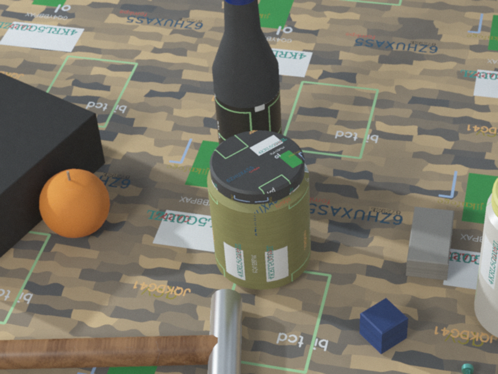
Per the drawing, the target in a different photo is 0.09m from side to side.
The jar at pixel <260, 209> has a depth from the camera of 0.933m.
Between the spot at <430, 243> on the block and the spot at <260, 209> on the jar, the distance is 0.17m.
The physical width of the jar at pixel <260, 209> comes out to 0.084m.
